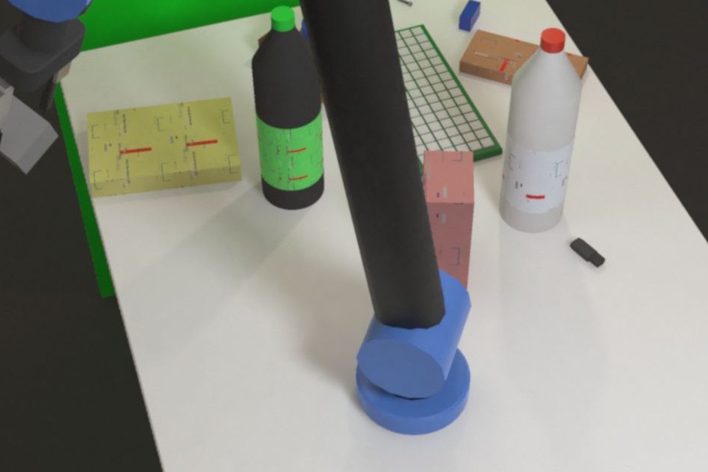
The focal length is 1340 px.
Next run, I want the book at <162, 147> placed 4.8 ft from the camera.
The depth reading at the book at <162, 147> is 6.3 ft.
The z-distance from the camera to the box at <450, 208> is 5.4 ft.
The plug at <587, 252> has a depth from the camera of 5.9 ft.
